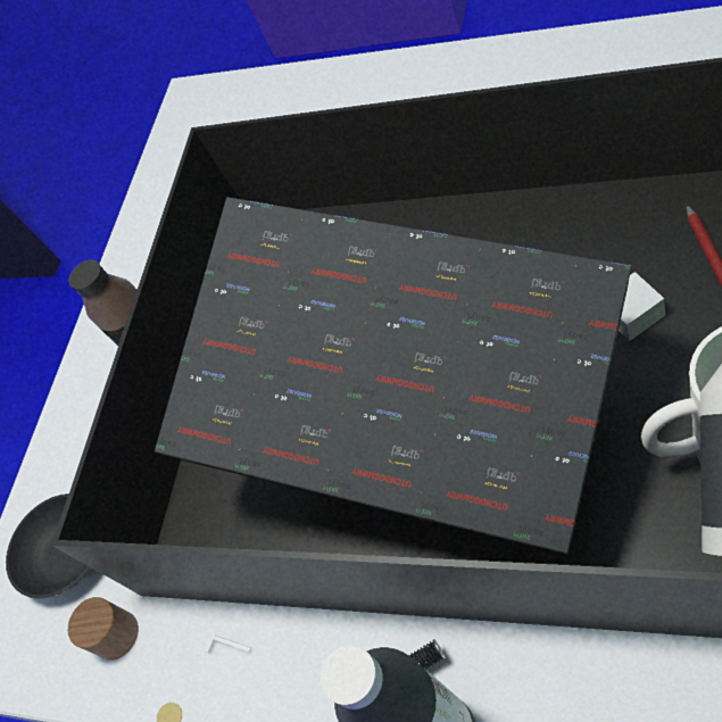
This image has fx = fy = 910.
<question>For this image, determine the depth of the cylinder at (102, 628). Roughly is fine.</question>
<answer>69 cm.</answer>
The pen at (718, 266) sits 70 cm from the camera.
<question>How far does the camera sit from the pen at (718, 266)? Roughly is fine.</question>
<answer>70 cm.</answer>
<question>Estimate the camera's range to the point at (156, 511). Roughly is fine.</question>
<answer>75 cm.</answer>
